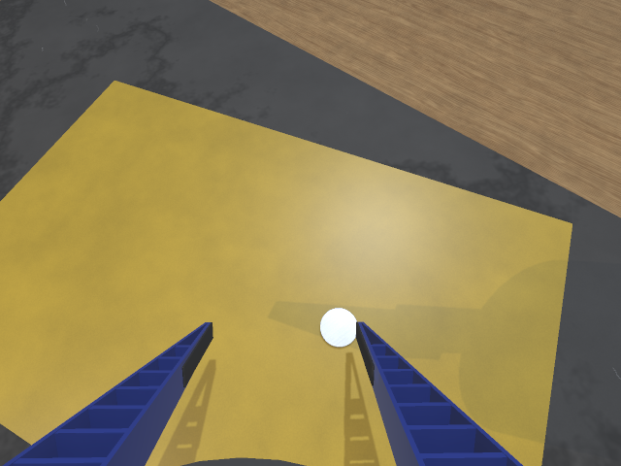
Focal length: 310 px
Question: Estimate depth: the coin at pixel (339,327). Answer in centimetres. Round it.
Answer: 20

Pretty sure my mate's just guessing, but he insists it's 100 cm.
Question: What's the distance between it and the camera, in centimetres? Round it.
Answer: 20

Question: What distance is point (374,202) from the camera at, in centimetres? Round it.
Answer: 23

